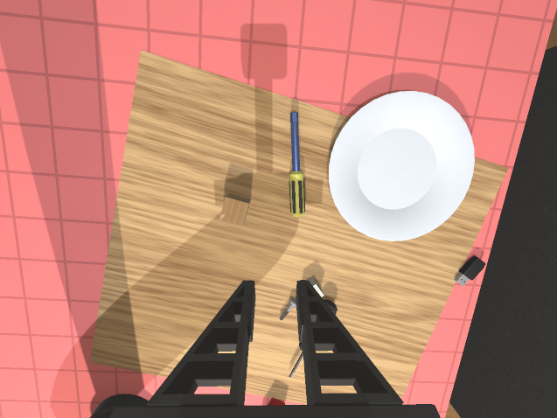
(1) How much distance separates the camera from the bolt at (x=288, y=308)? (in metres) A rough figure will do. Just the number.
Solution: 0.31
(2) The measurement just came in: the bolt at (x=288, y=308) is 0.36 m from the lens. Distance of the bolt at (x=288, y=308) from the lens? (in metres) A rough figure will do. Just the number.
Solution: 0.36
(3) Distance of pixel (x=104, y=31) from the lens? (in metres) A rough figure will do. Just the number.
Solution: 0.29
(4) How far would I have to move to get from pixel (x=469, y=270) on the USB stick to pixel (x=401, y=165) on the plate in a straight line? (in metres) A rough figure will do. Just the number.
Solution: 0.19
